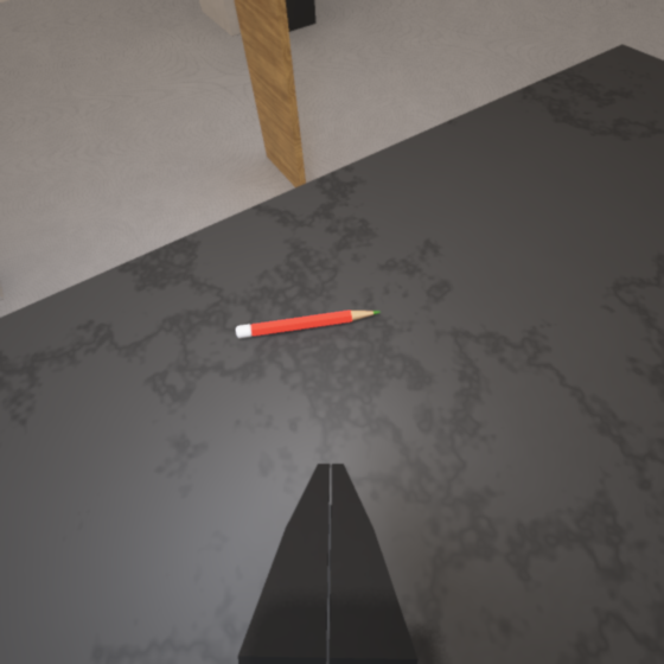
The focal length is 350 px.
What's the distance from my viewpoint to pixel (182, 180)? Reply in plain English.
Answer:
Roughly 1615mm from the viewpoint.
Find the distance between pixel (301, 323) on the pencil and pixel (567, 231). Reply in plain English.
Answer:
Approximately 253mm.
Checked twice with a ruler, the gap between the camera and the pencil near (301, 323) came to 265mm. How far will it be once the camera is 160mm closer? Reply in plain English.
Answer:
That would be 105mm.
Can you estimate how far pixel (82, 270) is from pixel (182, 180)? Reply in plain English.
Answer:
Straight line: 595mm.
